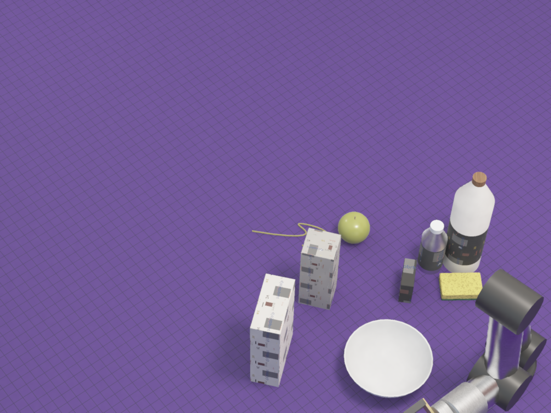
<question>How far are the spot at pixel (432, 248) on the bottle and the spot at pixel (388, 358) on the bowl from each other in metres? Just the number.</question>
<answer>0.27</answer>
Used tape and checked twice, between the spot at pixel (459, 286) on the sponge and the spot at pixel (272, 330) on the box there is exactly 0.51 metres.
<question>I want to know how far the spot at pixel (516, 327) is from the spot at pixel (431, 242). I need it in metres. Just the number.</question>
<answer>0.47</answer>
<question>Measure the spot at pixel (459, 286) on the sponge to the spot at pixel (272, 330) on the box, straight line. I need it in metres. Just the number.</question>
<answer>0.51</answer>
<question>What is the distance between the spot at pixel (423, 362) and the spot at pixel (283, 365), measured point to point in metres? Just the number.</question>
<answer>0.29</answer>
